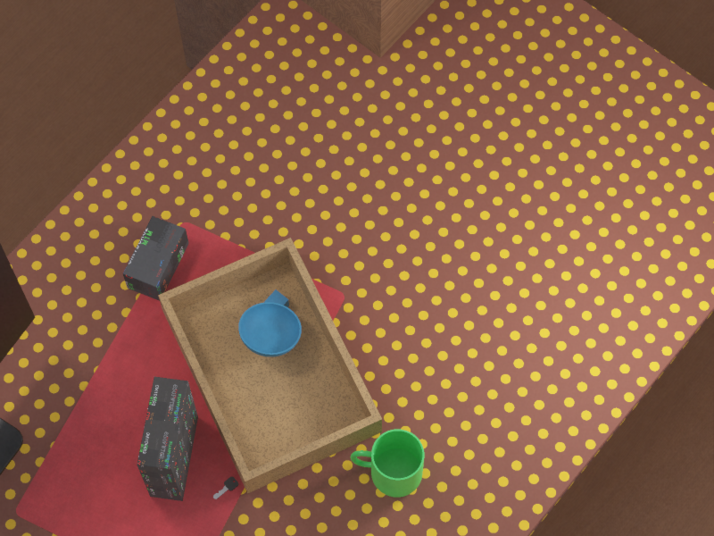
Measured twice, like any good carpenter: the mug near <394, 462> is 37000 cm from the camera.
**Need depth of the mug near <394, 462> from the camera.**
It looks closer to 313 cm, so I'd double-check that 37000 cm.

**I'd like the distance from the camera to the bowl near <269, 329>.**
320 cm

